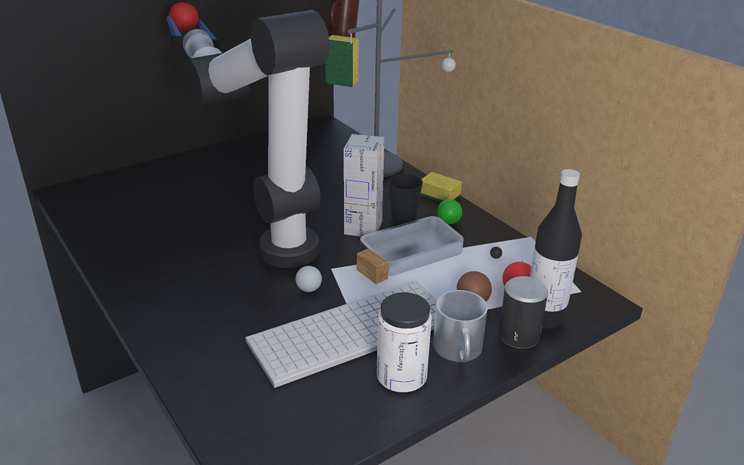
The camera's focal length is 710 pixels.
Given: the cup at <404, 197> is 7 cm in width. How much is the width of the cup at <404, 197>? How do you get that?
Actual span ≈ 7.0 cm, as given
Answer: 7.0 cm
